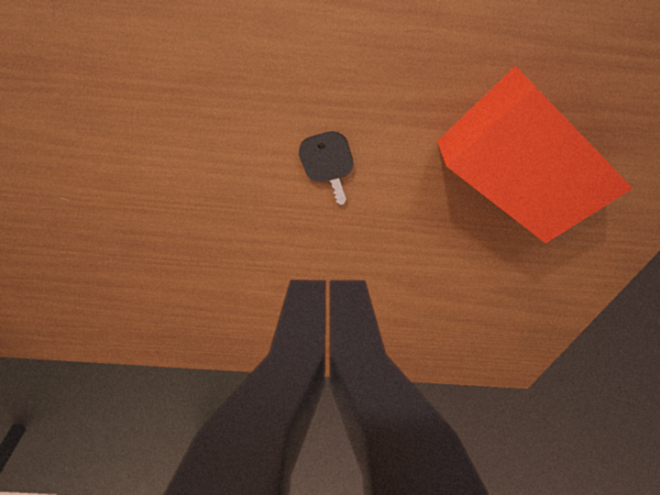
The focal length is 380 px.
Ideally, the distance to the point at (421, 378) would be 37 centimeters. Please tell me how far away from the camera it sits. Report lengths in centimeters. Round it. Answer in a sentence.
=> Measured from the camera, the point at (421, 378) is 38 centimeters away.
